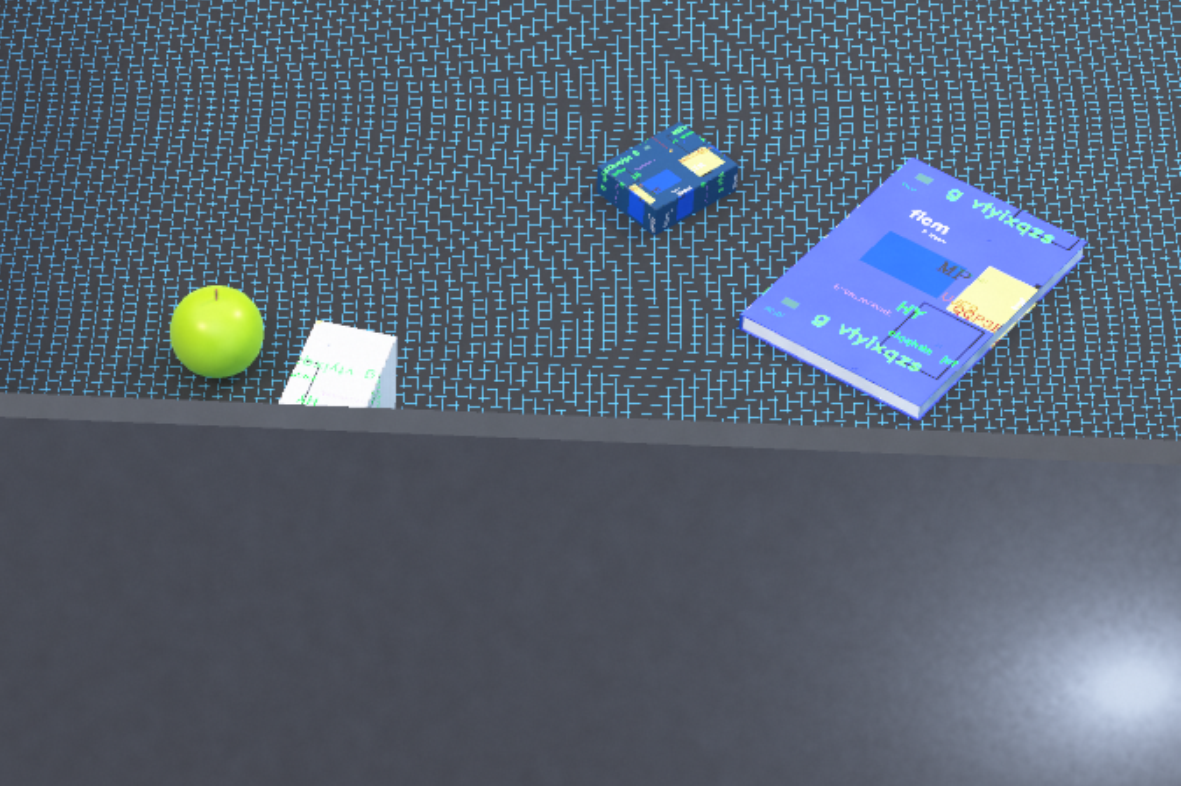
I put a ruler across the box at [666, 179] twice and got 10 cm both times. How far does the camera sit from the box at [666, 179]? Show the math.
Real size ≈ 10.0 cm (as stated)
Edge pixels: (616, 206), (717, 150)
Size in pixels = √((717 - 616)² + (206 - 150)²) = 115 px
Focal length ≈ 4190 px
Distance from the camera = focal length · real size / size in pixels = 4190 · 10.0 / 115 = 364.3 cm
